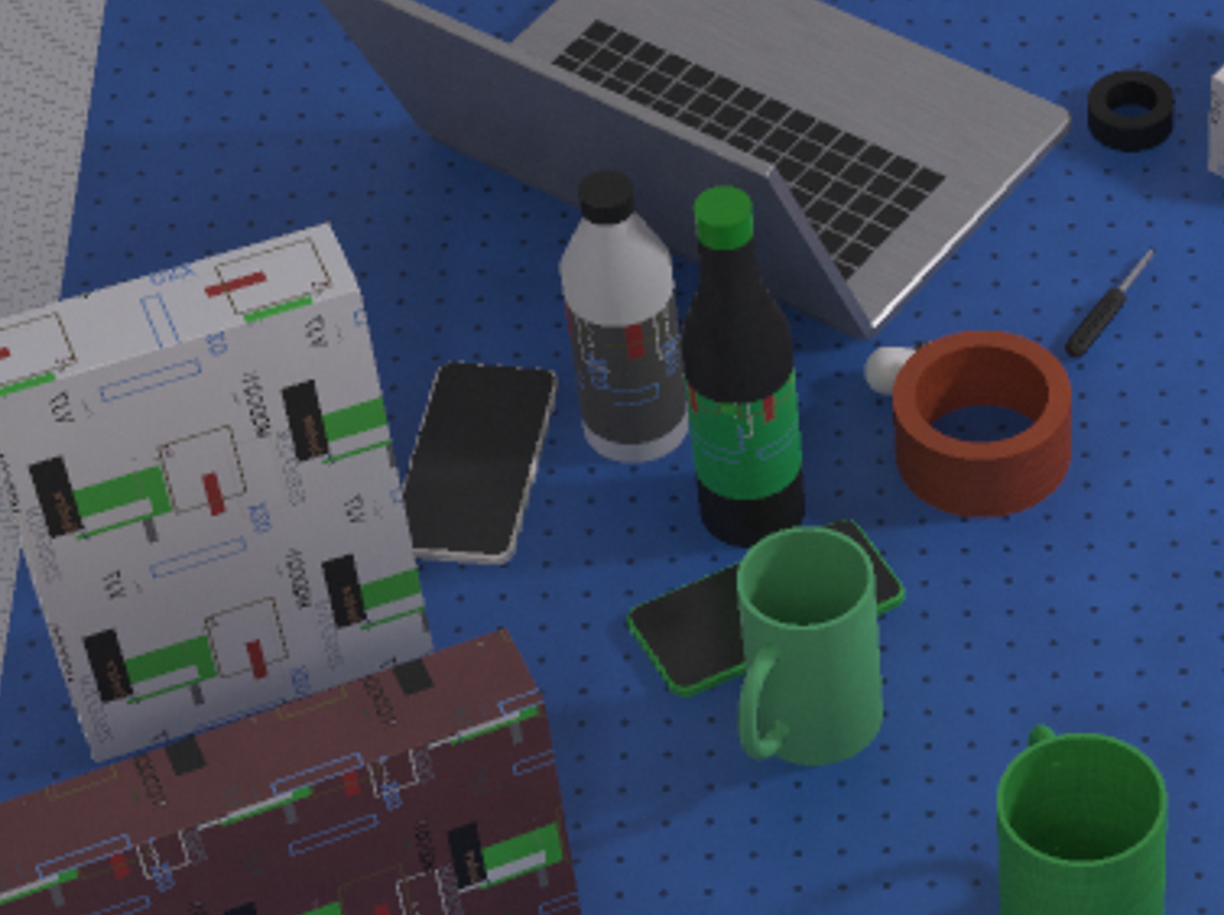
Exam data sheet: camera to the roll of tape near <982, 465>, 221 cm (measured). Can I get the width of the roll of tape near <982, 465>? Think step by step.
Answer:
Depth = 221.0 cm (from the question)
Edges: (894, 425), (1069, 425)
Apparent span = 1069 - 894 = 175 px
Focal length ≈ 3940 px
Physical span = depth * apparent span / focal length = 221.0 * 175 / 3940 = 9.8 cm
